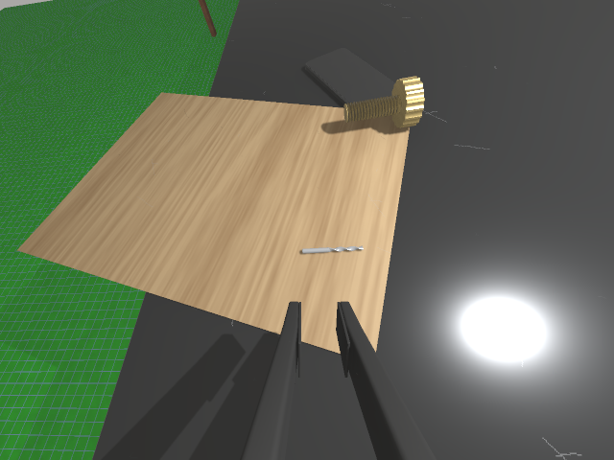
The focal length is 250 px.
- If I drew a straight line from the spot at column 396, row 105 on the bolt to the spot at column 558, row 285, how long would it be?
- Looks like 209 mm.
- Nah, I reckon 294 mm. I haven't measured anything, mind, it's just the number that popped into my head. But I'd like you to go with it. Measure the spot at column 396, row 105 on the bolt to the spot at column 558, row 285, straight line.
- My estimate is 209 mm.
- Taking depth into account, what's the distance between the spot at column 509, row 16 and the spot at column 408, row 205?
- Looks like 400 mm.
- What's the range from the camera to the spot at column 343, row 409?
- The depth is 161 mm.
